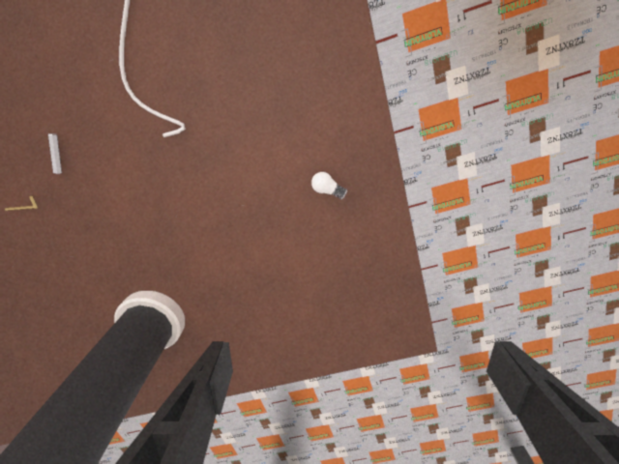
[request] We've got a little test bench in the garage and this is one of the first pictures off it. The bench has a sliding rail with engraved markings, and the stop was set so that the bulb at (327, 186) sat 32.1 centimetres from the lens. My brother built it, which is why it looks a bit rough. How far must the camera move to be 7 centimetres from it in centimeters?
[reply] 25.1 centimetres
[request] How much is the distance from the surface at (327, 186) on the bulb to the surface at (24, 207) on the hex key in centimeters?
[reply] 34 centimetres
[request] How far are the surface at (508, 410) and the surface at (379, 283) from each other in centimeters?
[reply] 152.1 centimetres
